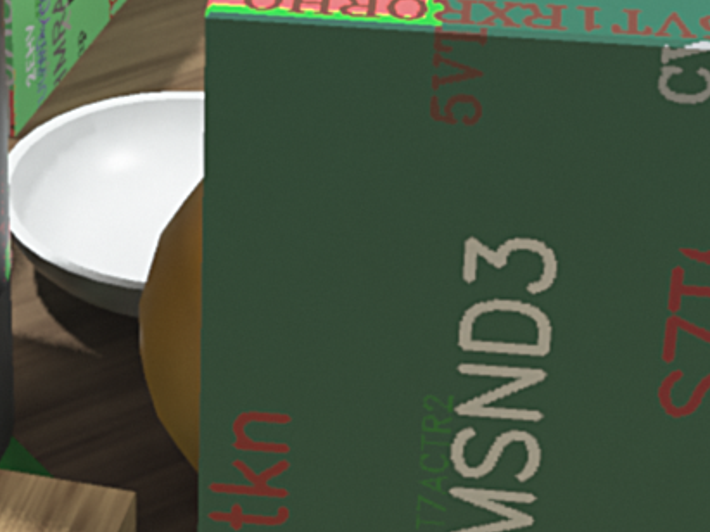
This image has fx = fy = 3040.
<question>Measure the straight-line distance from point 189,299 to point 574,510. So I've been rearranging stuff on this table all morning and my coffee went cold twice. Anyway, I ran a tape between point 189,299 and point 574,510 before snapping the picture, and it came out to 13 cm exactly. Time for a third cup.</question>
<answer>13 cm</answer>
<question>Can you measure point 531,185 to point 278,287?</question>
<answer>5 cm</answer>
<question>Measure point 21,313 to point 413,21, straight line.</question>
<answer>28 cm</answer>
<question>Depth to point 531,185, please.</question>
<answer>53 cm</answer>
